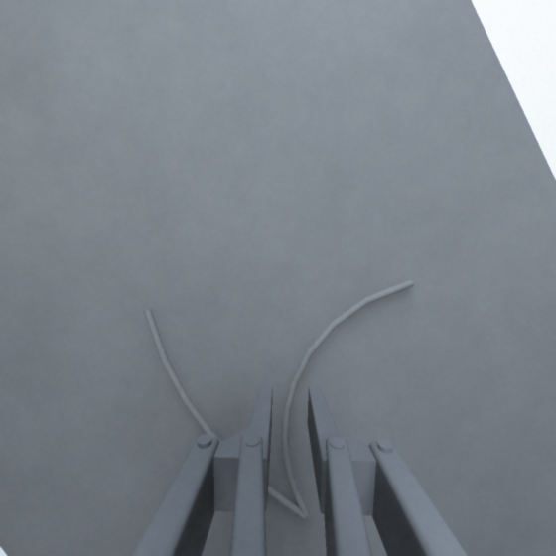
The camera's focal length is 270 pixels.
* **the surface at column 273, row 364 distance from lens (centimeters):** 21
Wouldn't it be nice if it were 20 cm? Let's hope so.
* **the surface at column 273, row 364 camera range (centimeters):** 21
